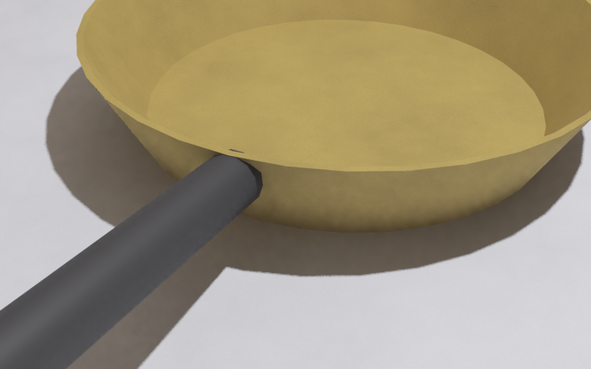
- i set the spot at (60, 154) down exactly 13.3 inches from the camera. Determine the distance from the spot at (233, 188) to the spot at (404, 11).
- 7.9 inches
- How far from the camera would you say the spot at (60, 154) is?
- 13.3 inches
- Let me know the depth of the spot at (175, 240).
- 9 inches
